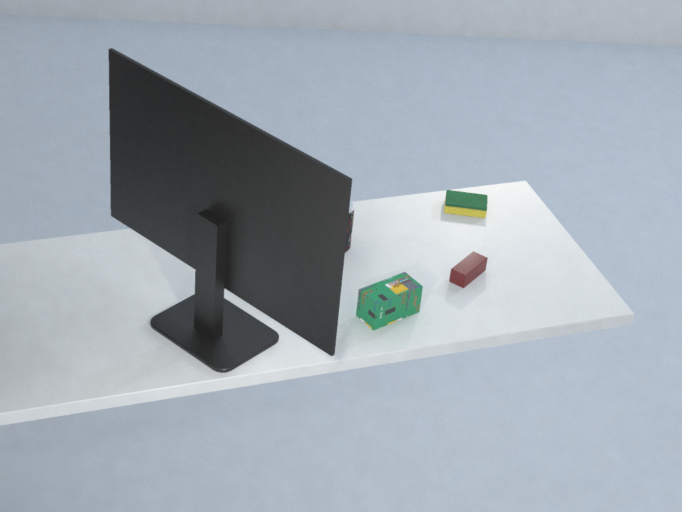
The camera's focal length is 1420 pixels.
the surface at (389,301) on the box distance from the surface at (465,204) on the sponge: 48 cm
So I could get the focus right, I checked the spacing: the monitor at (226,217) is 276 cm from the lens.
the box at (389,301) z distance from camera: 297 cm
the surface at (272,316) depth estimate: 278 cm
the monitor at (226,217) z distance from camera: 276 cm
